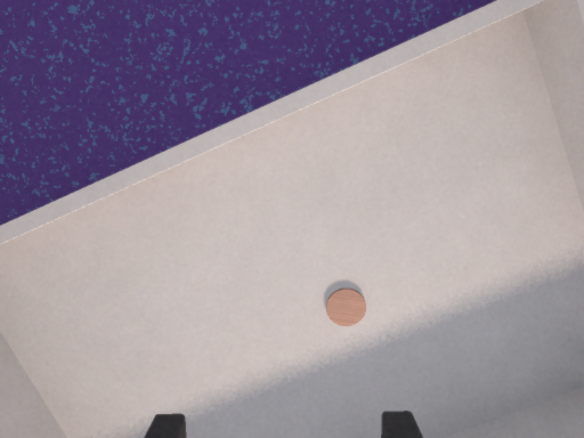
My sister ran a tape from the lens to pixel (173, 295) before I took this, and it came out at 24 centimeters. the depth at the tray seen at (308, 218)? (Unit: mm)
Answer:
230
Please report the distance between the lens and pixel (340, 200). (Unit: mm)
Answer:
227
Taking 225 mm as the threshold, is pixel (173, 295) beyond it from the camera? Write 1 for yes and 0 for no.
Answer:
1
